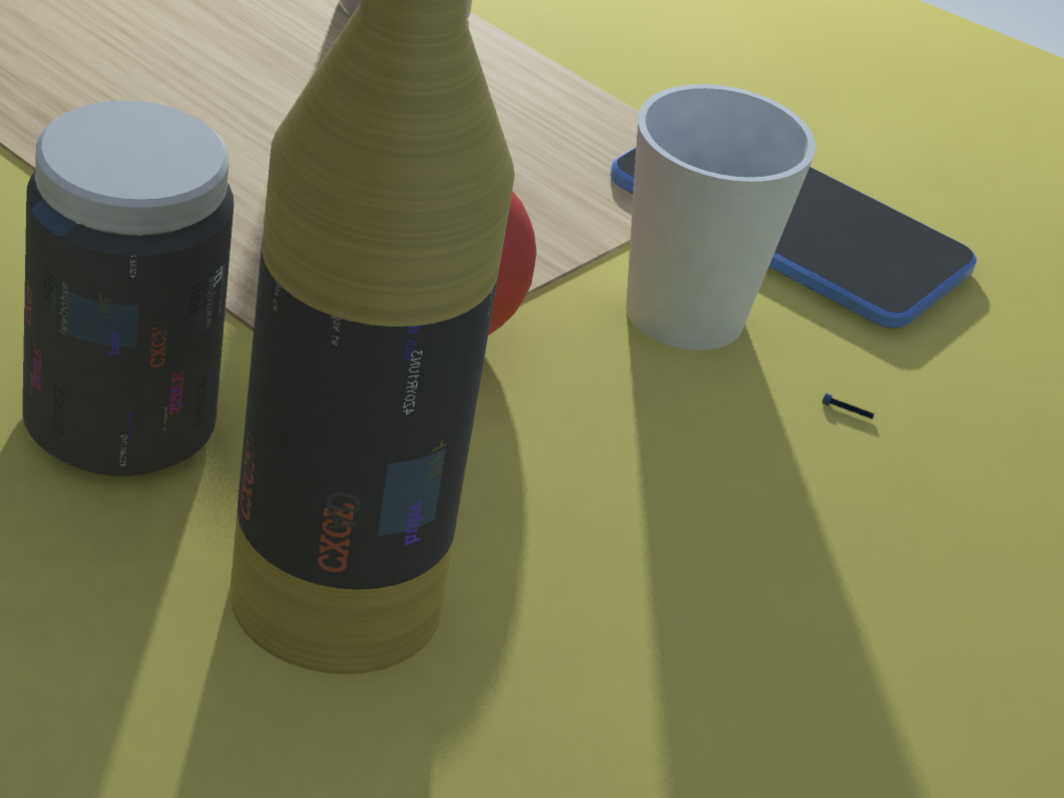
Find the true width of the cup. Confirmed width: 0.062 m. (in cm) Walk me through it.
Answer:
Physical size = 6.2 cm (your figure)
So the width is 6.2 cm.
